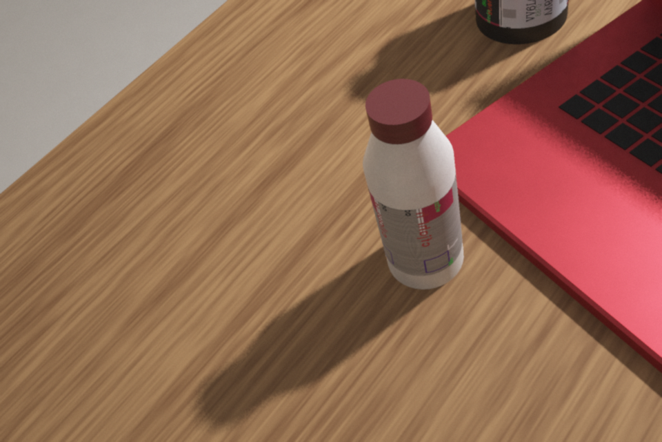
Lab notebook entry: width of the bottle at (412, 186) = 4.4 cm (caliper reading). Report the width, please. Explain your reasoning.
Actual span ≈ 4.4 cm (given)
No estimate is needed, so the answer is 4.4 cm.
